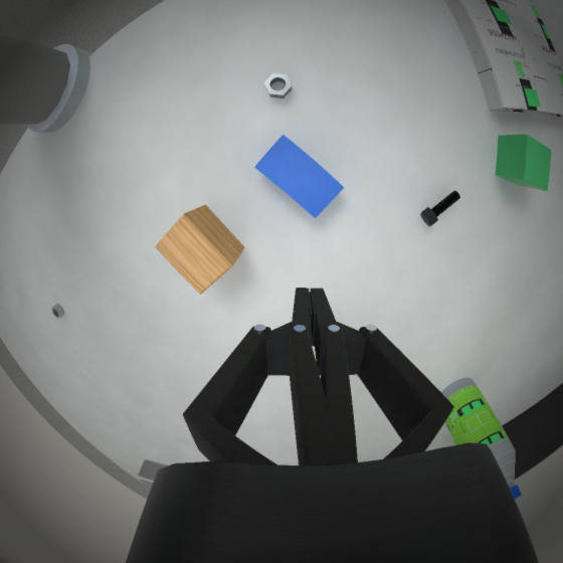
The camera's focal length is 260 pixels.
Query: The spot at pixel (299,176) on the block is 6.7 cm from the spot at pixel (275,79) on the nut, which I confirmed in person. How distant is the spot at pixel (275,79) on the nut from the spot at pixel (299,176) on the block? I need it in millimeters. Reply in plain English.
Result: The segment joining the spot at pixel (299,176) on the block and the spot at pixel (275,79) on the nut has a length of 67 millimeters.
